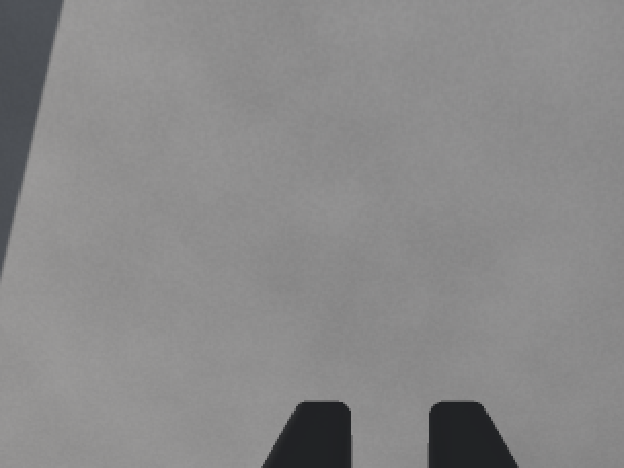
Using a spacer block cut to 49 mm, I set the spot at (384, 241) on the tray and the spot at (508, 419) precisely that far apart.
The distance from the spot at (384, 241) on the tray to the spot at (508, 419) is 49 mm.
